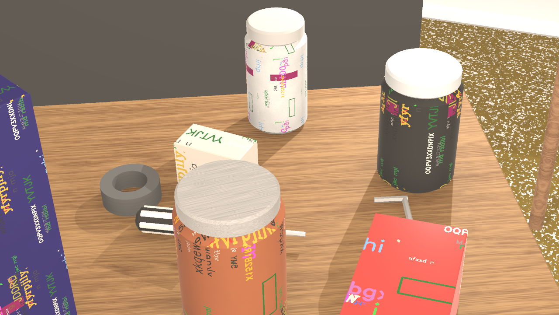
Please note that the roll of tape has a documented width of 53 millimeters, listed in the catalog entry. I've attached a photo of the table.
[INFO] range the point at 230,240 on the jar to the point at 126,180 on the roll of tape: 254 millimeters
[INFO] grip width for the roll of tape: 53 millimeters
